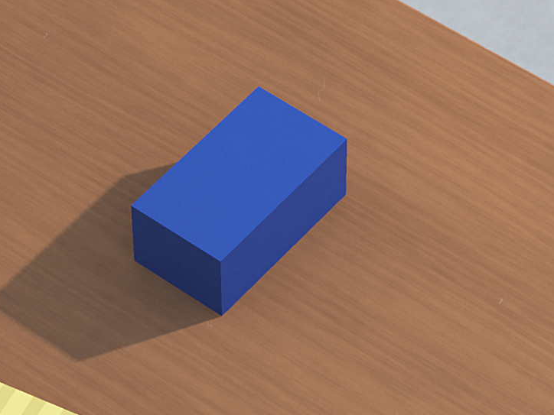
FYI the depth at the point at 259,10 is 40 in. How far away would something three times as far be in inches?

120 in.

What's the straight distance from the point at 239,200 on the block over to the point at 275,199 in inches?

Roughly 0.4 in.

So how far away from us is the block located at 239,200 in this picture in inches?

Roughly 36.8 in.

